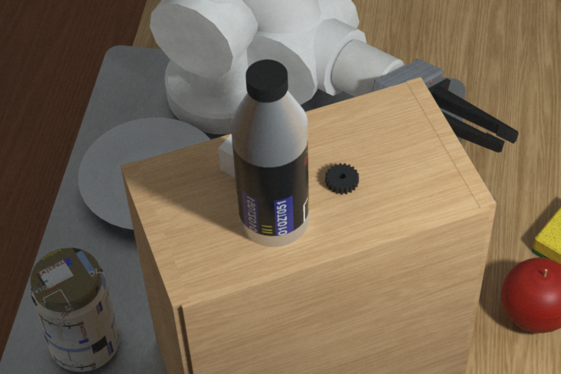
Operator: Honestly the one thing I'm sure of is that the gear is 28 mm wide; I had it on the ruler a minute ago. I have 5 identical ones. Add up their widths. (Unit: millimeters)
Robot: 140
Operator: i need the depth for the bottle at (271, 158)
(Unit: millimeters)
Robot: 926
